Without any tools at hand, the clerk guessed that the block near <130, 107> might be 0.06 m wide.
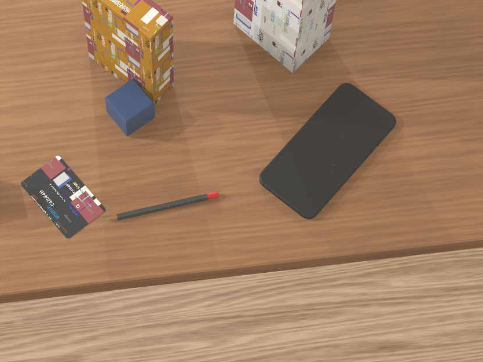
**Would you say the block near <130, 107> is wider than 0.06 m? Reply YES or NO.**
NO

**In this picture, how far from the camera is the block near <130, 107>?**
1.61 m

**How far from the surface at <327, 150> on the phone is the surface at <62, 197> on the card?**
0.3 m

